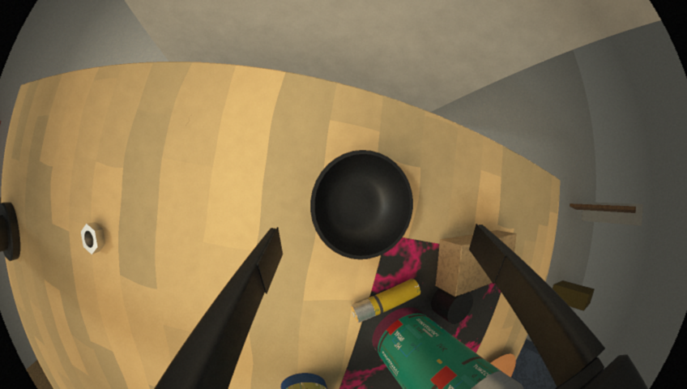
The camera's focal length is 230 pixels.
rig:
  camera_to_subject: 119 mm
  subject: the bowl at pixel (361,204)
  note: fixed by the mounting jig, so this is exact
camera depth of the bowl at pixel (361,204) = 119 mm
